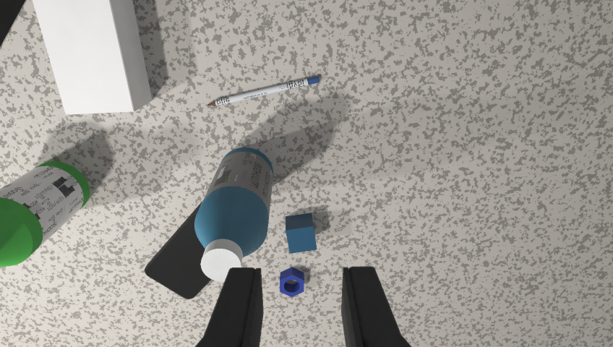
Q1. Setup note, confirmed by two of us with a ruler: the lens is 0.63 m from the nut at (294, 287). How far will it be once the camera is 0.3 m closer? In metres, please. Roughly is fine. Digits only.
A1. 0.33

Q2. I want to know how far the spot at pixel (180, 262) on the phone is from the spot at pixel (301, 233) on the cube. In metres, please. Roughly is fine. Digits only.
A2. 0.21

